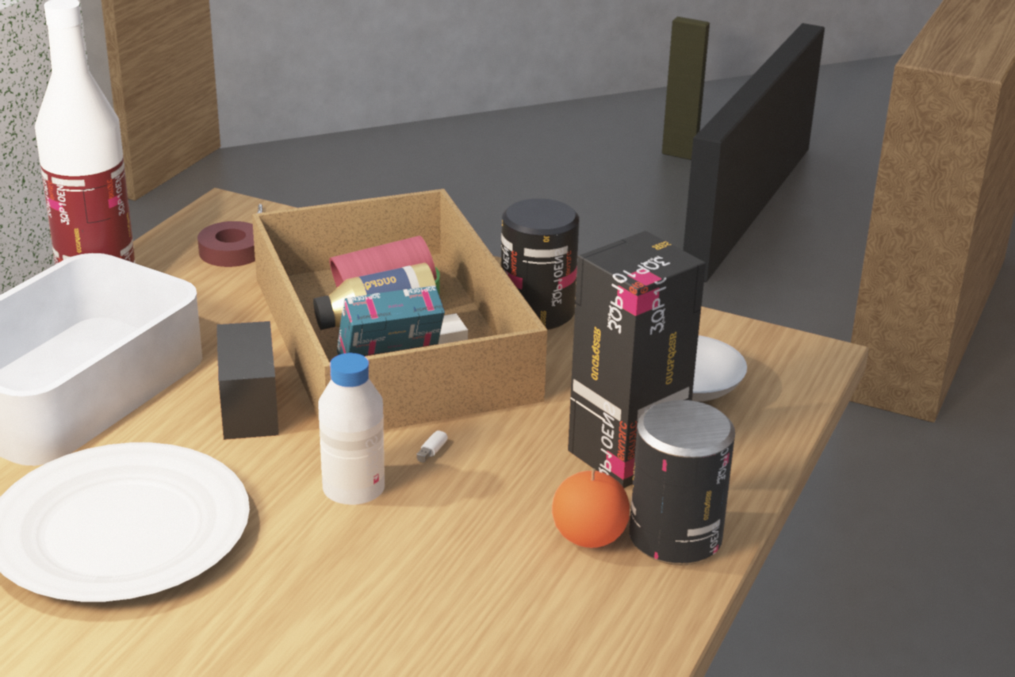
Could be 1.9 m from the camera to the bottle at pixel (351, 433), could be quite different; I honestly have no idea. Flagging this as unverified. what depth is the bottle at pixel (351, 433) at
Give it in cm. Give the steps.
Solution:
True size ≈ 12.6 cm
Opposite edges: (349, 353), (354, 503)
Apparent size = √((354 − 349)² + (503 − 353)²) = 150 px
Focal length ≈ 1550 px
Depth = focal length × true size ÷ apparent size = 1550 × 12.6 ÷ 150 = 130.2 cm
